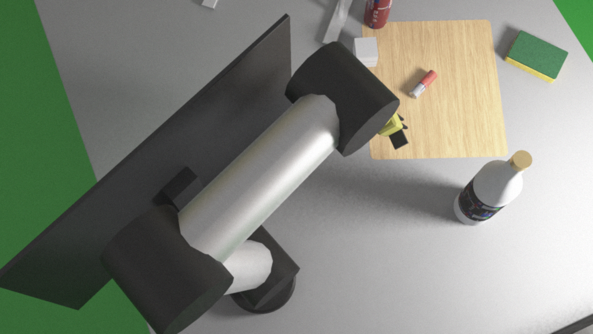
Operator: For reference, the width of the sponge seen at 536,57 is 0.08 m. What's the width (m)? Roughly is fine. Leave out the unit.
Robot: 0.08
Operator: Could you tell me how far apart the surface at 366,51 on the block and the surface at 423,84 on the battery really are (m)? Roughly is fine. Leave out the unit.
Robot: 0.14
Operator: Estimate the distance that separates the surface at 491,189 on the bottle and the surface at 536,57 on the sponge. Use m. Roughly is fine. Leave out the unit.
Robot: 0.44
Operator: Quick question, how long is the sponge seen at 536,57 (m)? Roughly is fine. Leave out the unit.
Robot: 0.11
